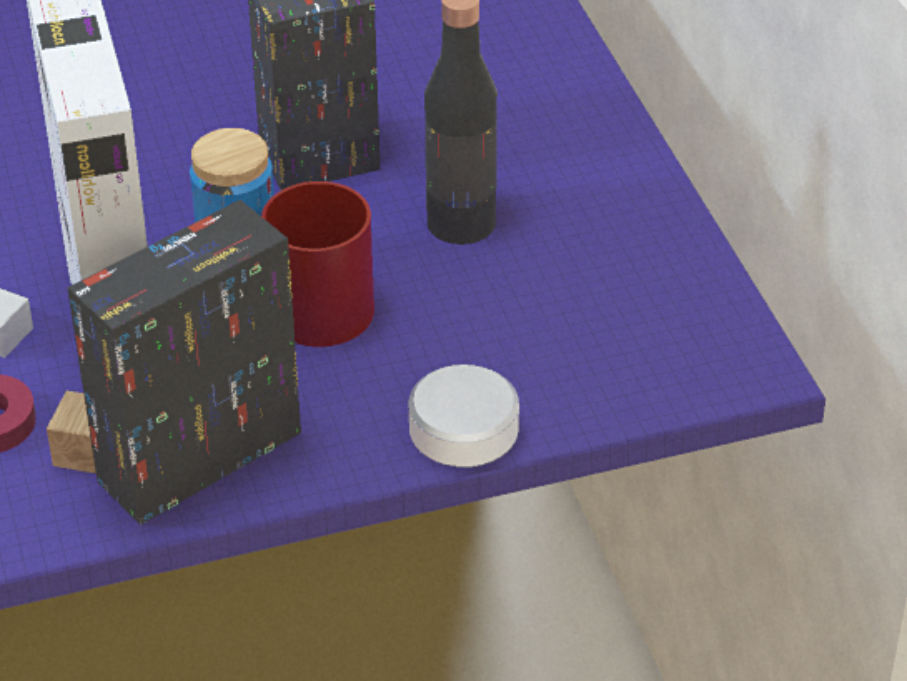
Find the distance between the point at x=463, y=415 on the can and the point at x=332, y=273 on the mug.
0.16 m
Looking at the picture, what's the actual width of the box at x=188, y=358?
0.17 m
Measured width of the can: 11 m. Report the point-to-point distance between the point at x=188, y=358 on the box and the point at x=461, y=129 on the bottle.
0.35 m
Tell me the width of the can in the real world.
11 m can't be right. It looks like about 0.08 m.
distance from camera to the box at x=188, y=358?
1.65 m
